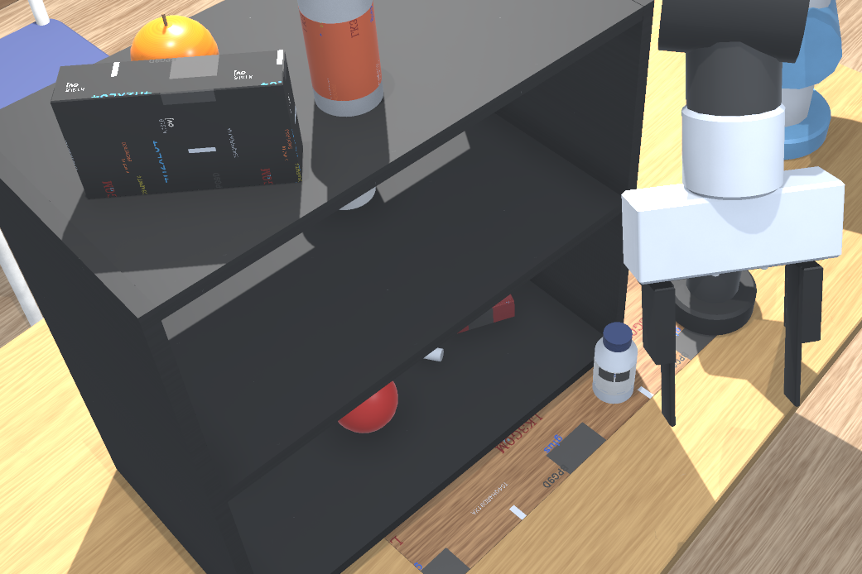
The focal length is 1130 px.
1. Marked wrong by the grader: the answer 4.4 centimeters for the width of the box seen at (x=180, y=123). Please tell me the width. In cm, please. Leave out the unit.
9.3
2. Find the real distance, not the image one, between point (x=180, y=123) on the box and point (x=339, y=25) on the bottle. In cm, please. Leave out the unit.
12.9
